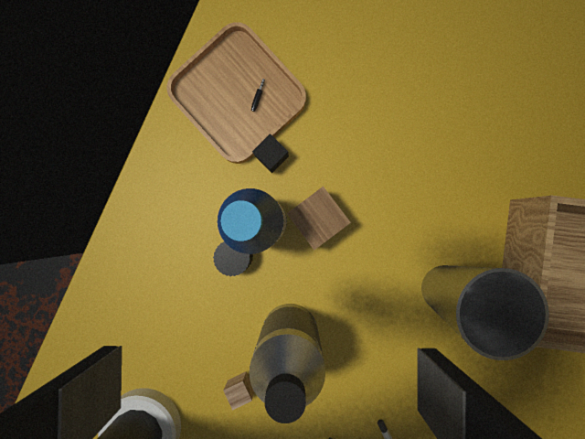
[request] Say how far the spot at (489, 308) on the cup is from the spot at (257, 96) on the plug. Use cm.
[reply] 34.6
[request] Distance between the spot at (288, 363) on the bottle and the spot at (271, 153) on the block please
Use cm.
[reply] 21.6
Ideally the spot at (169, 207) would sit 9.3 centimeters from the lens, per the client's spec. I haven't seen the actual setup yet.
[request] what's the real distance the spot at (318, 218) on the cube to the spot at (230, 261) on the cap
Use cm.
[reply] 10.9
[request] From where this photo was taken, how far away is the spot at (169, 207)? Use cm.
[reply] 39.1
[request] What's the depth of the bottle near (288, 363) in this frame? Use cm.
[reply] 25.7
